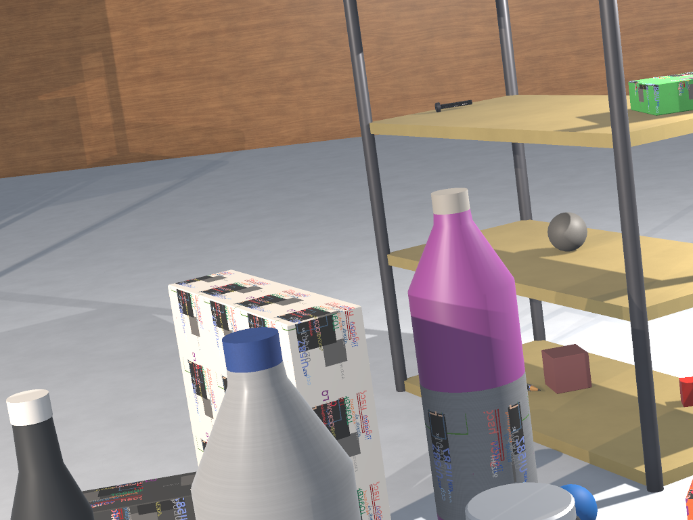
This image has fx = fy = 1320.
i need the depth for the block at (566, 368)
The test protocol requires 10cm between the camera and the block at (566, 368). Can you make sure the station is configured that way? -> Close to 146.9cm.
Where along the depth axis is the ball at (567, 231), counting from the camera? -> Somewhere near 142.5cm.
